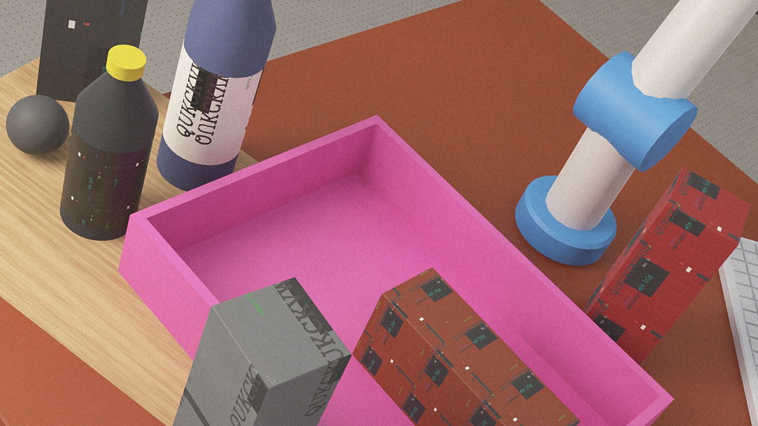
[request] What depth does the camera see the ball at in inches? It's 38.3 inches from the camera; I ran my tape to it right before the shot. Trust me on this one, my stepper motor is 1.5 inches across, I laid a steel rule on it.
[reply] 38.3 inches
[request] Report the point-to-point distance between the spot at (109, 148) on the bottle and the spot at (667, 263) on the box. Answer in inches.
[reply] 19.7 inches
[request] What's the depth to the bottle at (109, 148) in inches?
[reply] 34.9 inches
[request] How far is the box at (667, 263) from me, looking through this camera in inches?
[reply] 38.1 inches
